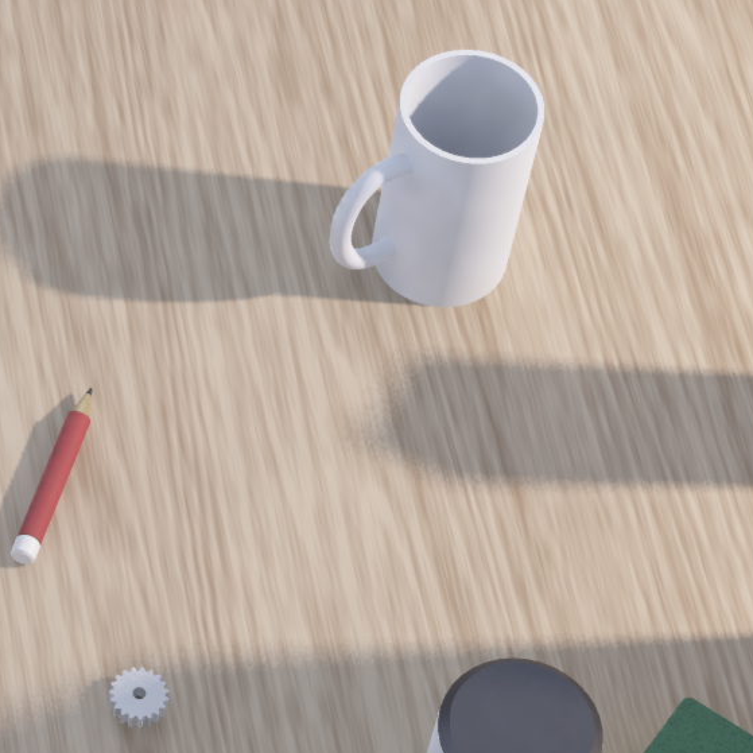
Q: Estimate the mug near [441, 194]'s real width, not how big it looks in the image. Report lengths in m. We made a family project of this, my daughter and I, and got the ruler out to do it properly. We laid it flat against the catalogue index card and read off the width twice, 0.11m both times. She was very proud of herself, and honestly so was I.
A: 0.07
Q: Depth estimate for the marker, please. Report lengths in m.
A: 1.49
